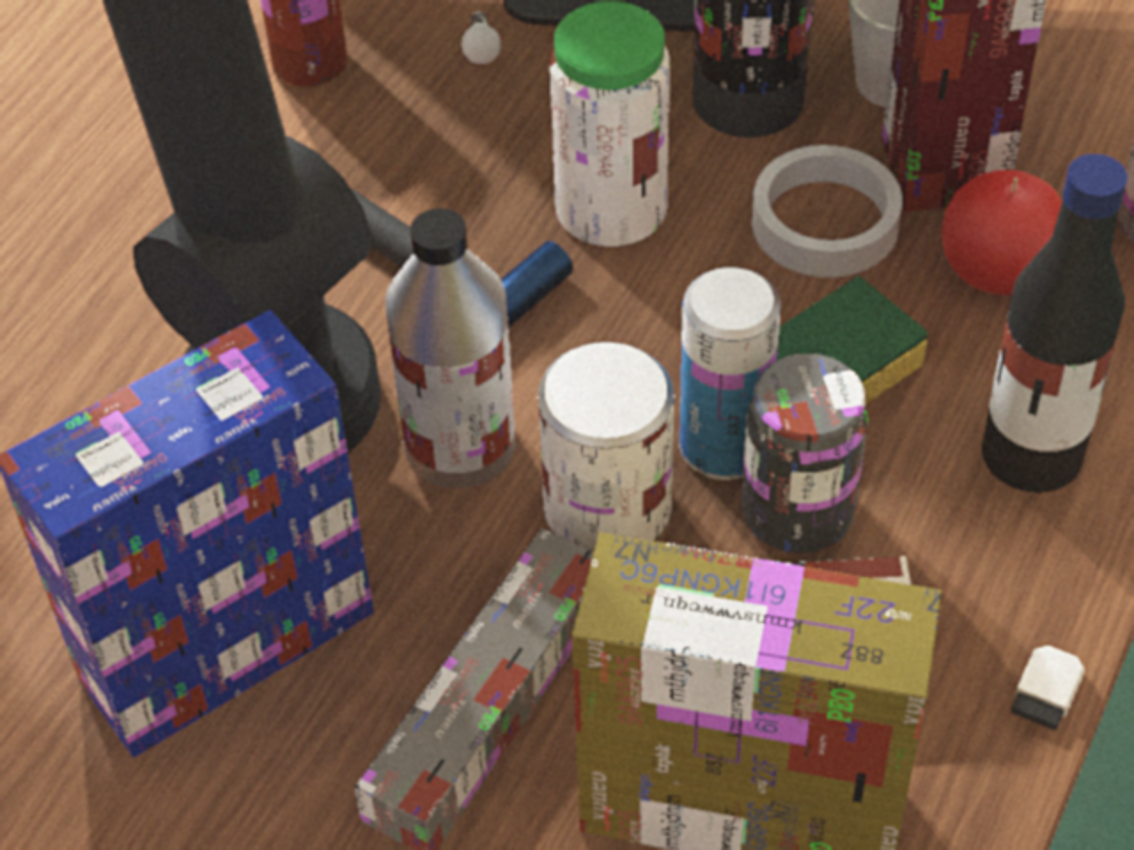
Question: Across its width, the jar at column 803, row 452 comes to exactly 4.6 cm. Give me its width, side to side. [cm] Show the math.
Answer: True size ~ 4.6 cm, as given
So the width is 4.6 cm.
